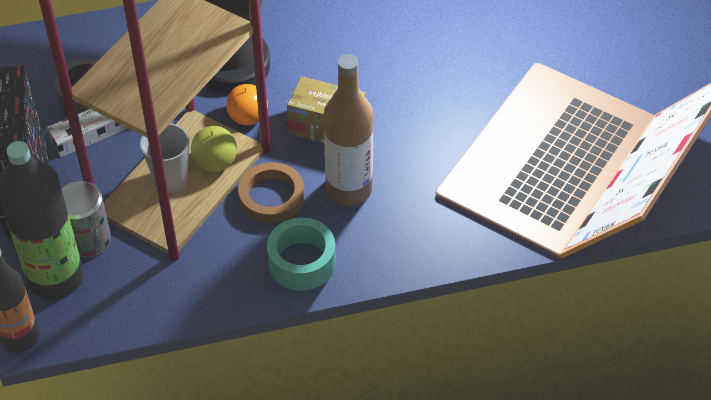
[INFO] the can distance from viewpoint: 2.16m
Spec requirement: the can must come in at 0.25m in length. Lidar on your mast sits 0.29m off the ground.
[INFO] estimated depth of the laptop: 2.34m
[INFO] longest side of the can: 0.12m
